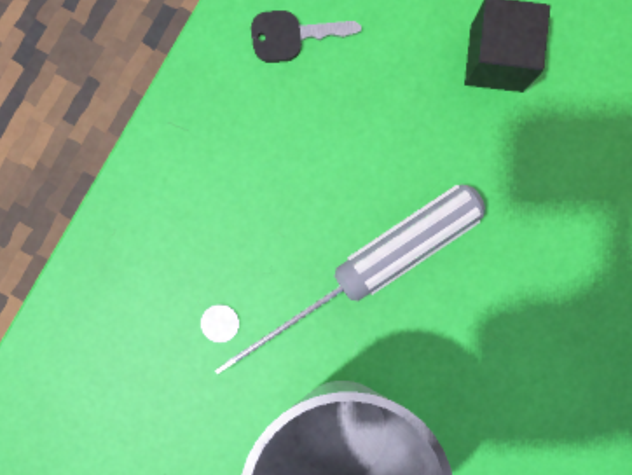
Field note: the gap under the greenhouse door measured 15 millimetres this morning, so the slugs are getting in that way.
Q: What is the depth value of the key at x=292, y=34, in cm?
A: 29.3cm.
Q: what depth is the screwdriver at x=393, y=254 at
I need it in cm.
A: 26.4cm.
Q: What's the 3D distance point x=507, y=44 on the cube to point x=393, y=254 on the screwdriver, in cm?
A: 10.6cm.
